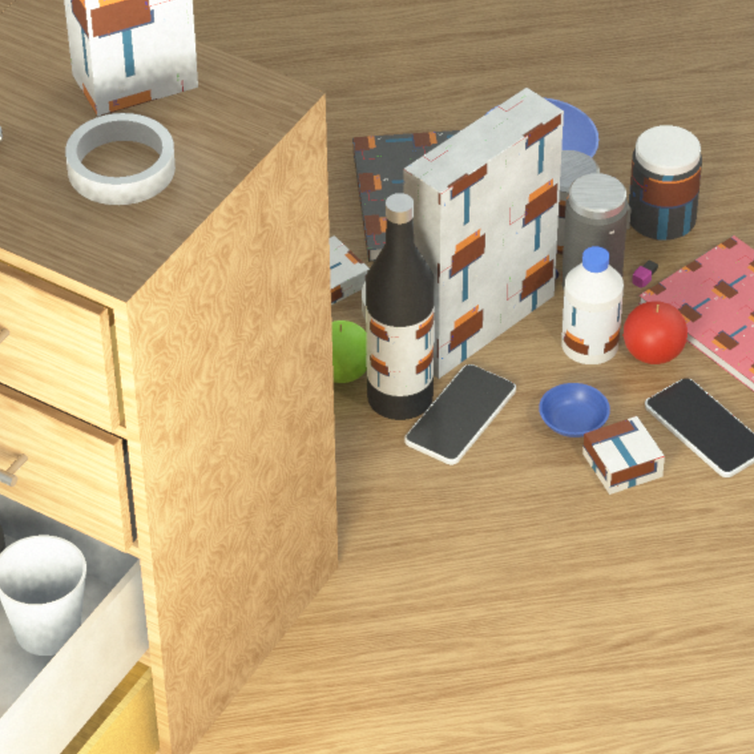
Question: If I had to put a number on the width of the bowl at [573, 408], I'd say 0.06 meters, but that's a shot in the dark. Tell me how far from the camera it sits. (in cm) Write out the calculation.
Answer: Real size: about 7.4 cm
Edges: (545, 423), (602, 394)
Size in the image = sqrt((602 - 545)^2 + (423 - 394)^2) = 64 px
Focal length: about 2830 px
Distance from the camera = focal length * real size / size in the image = 2830 * 7.4 / 64 = 327.2 cm
